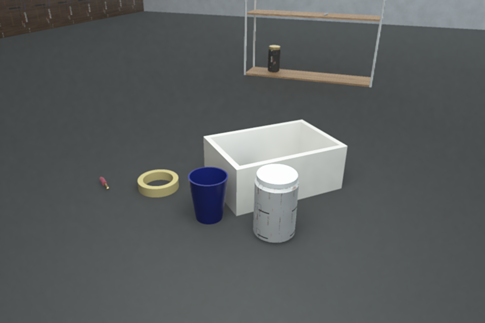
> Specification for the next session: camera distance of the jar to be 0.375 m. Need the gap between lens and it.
0.776 m
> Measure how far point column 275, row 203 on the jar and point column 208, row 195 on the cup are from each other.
0.149 m
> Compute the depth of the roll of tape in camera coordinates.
0.972 m
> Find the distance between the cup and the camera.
0.836 m
